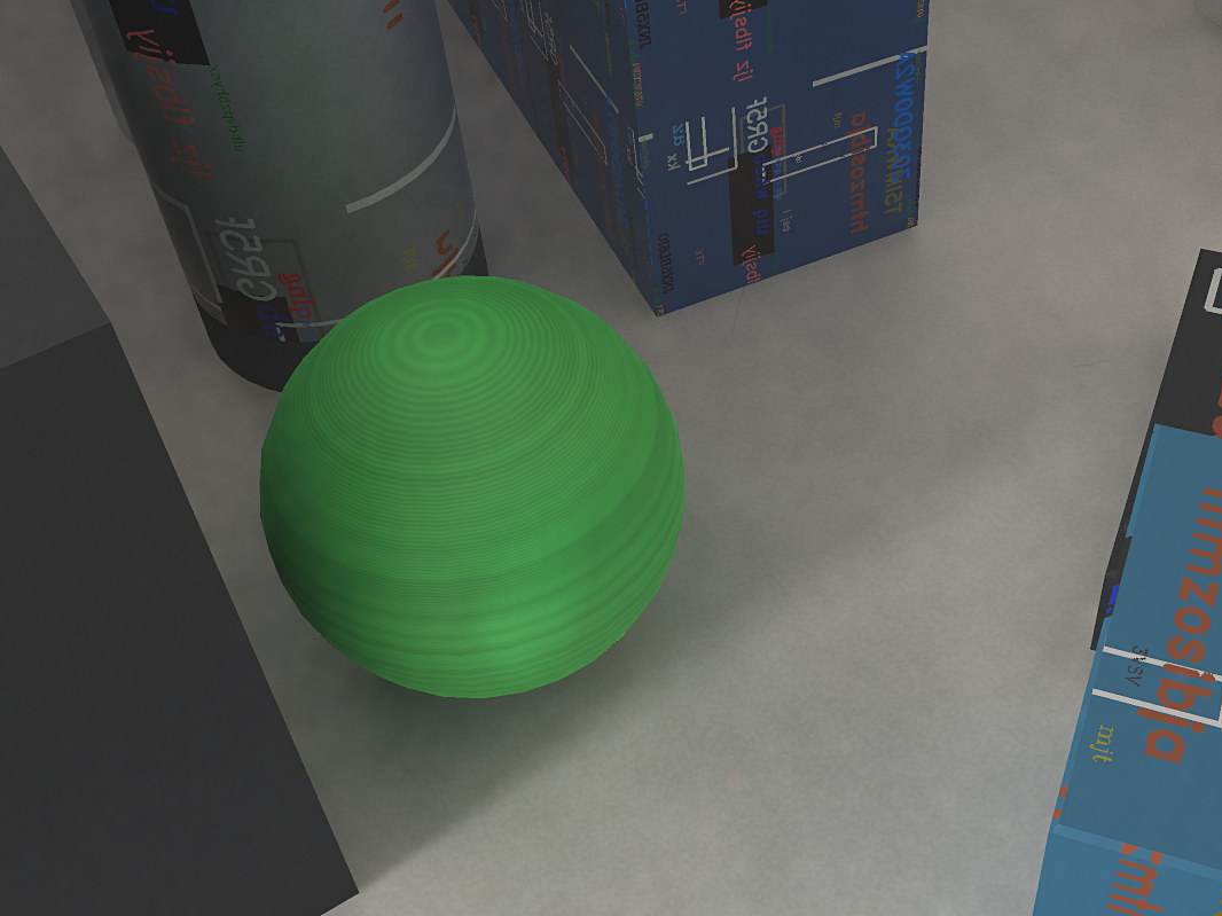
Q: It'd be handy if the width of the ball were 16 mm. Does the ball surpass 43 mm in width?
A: Yes.
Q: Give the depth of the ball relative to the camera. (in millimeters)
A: 233
